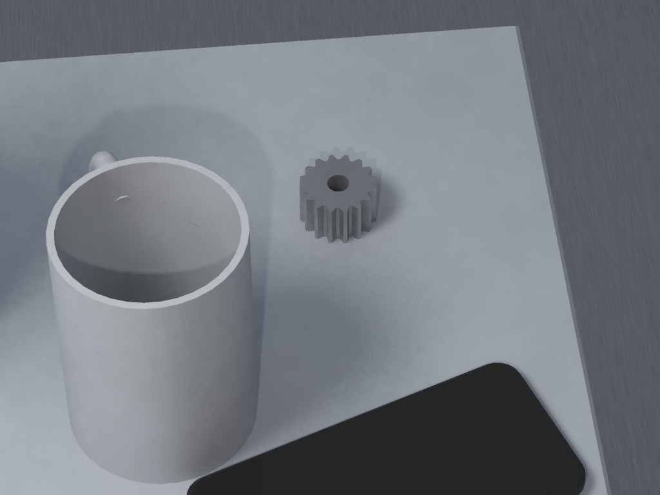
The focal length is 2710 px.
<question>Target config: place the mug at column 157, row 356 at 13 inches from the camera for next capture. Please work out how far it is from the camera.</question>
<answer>40.3 inches.</answer>
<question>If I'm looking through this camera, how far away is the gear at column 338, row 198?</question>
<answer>45.6 inches.</answer>
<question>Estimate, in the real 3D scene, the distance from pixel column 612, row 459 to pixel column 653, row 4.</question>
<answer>19 inches.</answer>
